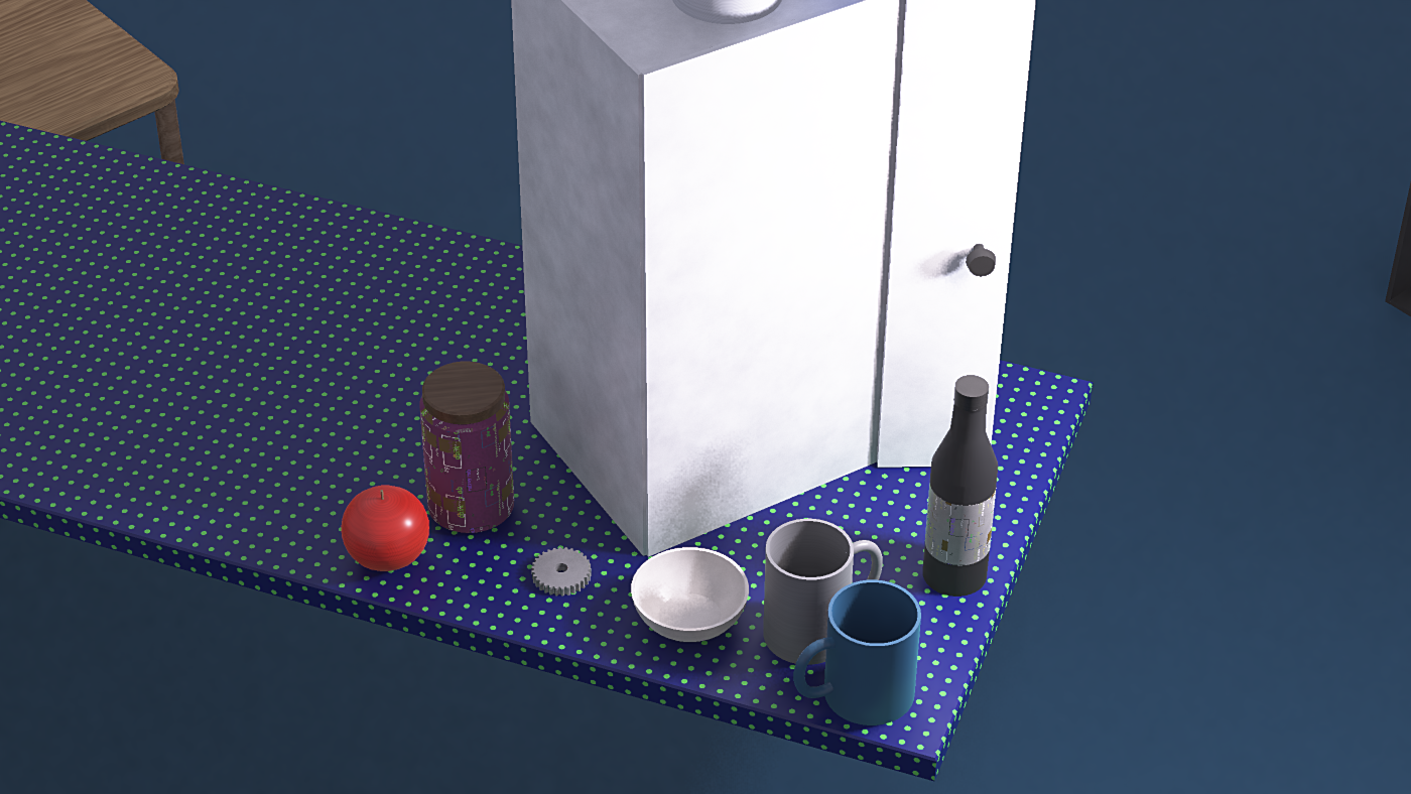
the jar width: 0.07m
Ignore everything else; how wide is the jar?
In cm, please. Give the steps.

Real size ≈ 7.0 cm, as given
No estimate is needed, so the answer is 7.0 cm.
